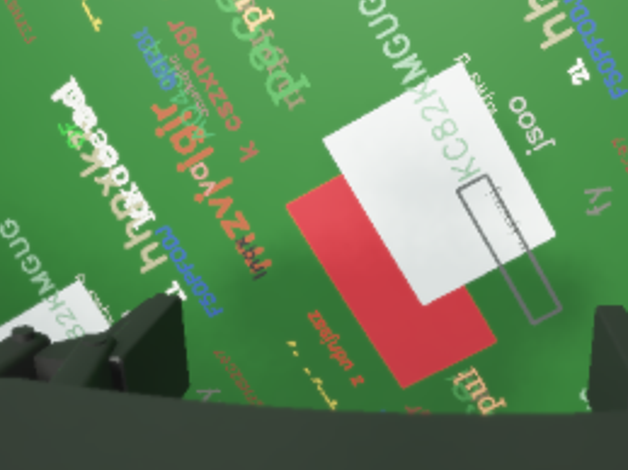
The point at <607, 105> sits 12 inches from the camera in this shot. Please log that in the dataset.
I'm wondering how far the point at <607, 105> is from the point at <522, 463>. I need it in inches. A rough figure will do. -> 11 inches.
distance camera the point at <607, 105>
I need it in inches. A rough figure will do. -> 12 inches.
